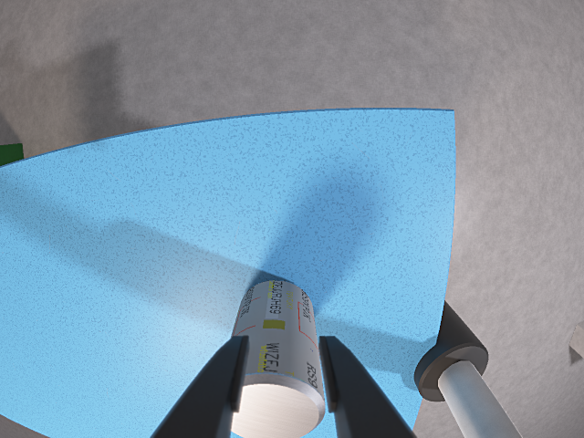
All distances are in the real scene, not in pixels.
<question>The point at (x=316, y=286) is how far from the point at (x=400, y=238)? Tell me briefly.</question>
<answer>8.4 centimetres or so.</answer>
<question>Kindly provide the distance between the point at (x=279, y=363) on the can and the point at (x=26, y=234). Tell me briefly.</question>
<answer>Looks like 30.9 centimetres.</answer>
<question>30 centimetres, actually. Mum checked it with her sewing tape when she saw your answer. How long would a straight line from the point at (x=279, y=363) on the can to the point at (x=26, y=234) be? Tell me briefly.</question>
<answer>I get 30 centimetres.</answer>
